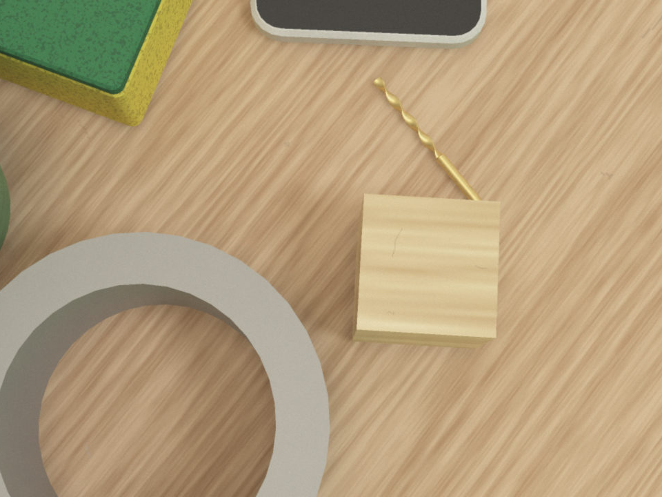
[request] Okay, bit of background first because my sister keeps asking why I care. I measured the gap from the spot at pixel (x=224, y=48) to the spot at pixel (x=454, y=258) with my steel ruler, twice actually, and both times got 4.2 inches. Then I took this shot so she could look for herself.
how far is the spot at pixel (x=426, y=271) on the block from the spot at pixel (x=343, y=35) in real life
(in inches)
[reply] 3.5 inches
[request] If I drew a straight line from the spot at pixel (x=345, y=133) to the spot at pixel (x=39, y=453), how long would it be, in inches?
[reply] 5.3 inches
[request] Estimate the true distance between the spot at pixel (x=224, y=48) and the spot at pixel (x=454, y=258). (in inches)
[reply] 4.2 inches
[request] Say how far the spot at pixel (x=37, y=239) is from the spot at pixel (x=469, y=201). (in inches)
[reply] 5.3 inches
